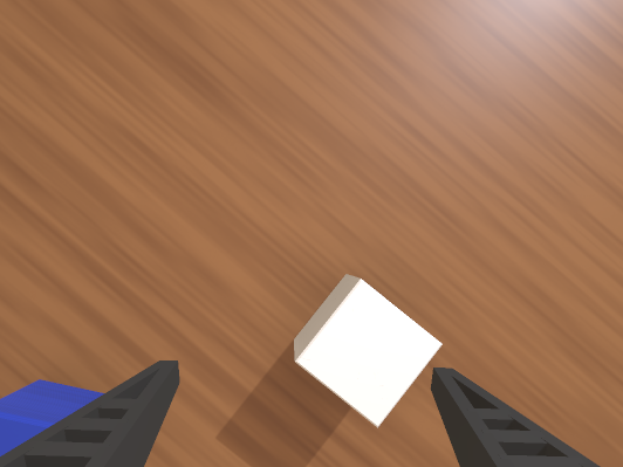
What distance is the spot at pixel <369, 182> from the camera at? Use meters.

0.19

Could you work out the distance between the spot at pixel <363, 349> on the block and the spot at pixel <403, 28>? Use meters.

0.15

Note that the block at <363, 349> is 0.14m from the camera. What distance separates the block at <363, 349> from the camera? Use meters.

0.14

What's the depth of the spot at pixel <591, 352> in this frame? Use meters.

0.18

